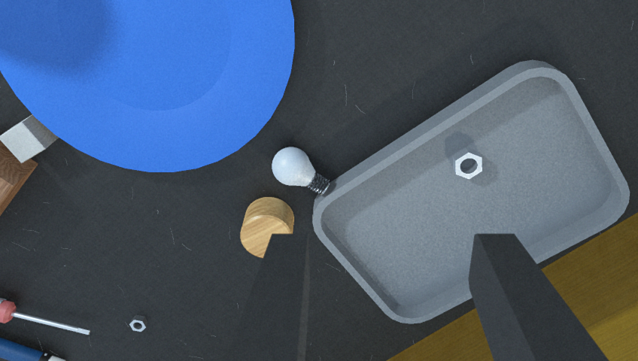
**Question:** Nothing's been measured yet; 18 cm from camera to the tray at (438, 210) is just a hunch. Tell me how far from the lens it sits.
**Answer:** About 41.9 cm from the camera.

